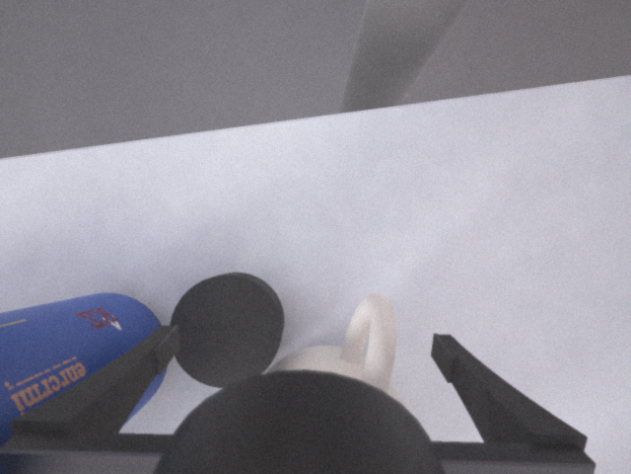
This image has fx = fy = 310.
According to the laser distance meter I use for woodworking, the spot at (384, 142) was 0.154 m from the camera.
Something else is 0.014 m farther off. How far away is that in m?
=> 0.168 m
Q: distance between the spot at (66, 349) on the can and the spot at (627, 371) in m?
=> 0.235 m
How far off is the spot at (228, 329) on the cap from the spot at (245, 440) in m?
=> 0.092 m
